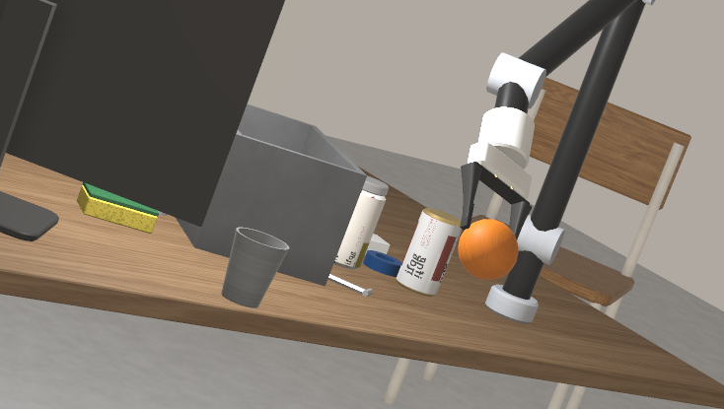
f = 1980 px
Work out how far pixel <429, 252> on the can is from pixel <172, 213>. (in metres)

0.59 meters

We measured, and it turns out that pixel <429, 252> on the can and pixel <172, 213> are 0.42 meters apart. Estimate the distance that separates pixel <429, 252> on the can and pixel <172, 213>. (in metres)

0.42 meters

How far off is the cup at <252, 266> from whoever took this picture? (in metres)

1.8 meters

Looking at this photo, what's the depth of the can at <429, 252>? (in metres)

2.13 meters

